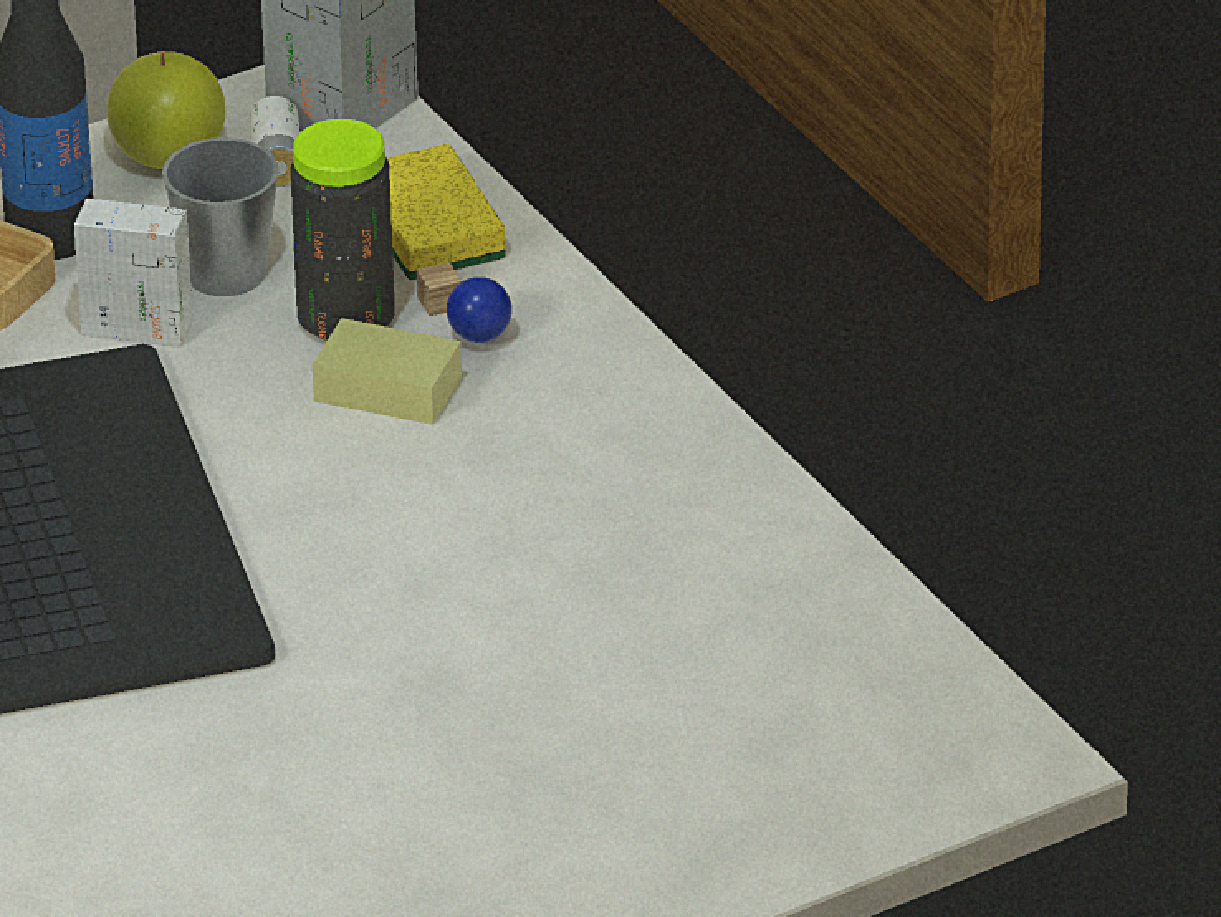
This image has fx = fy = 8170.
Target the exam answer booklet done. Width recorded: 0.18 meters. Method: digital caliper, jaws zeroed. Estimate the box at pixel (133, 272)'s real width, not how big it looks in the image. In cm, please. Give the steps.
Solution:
Depth ≈ 531.0 cm
Opposite edges: (78, 272), (189, 272)
Apparent size = 189 - 78 = 111 px
Physical size = depth * apparent size / focal length = 531.0 * 111 / 8170 = 7.2 cm
